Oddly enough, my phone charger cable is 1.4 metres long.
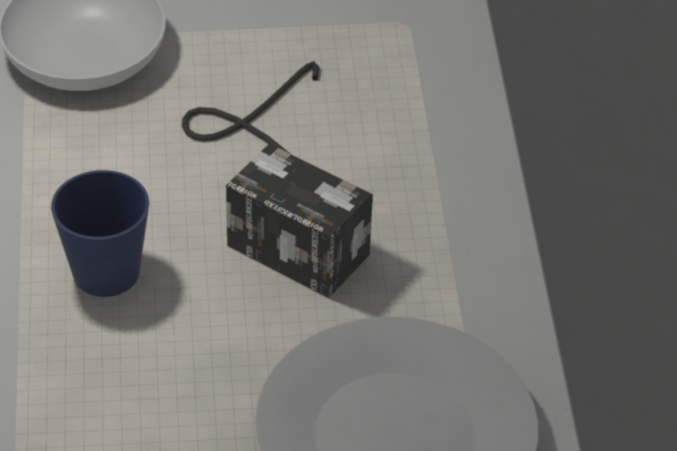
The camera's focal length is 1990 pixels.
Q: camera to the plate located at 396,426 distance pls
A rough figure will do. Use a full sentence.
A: The camera sees the plate located at 396,426 at a depth of 1.7 metres.
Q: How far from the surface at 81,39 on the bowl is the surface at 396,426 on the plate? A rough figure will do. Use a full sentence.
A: Measured in 3D, the distance from the surface at 396,426 on the plate to the surface at 81,39 on the bowl is 0.6 metres.
